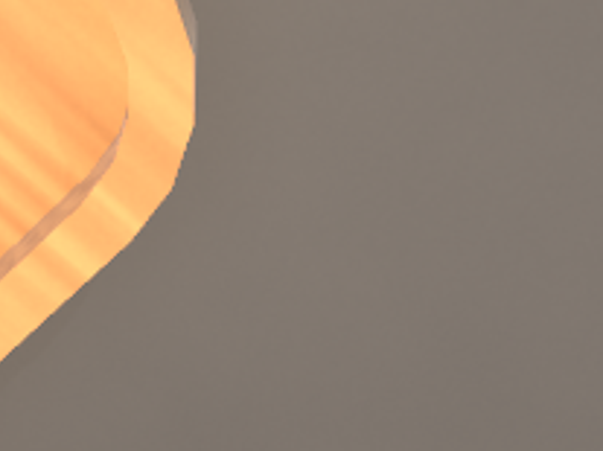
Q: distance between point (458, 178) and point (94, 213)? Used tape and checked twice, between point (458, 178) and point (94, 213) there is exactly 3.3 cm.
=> 3.3 cm.
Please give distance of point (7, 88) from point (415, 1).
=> 3.5 cm.
